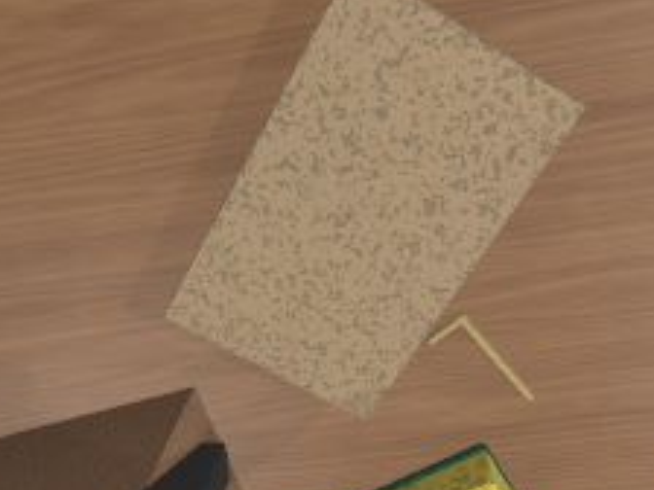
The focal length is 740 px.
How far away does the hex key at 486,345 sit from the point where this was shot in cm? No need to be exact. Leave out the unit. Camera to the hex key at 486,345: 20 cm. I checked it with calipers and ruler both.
20

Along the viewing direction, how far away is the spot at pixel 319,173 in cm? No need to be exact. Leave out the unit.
17

